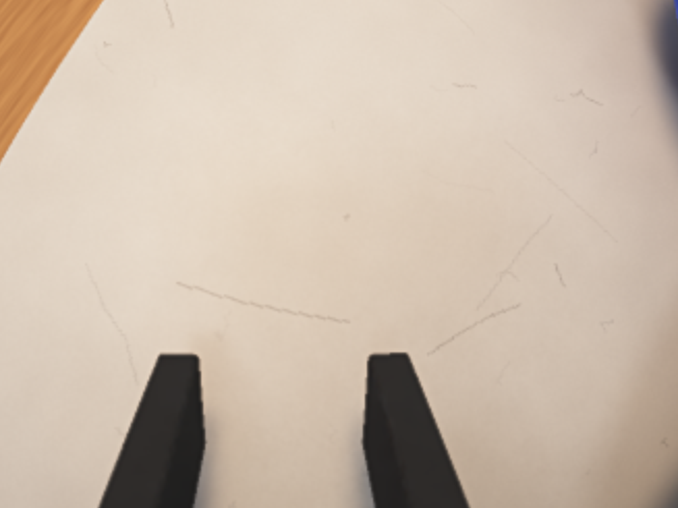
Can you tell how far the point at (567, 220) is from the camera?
About 5.5 in from the camera.
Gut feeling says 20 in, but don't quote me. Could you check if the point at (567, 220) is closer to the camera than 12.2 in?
yes
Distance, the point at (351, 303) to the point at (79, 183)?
Somewhere around 2.6 in.
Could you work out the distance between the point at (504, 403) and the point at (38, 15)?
Roughly 5.9 in.
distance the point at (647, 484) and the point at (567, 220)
Somewhere around 2.6 in.
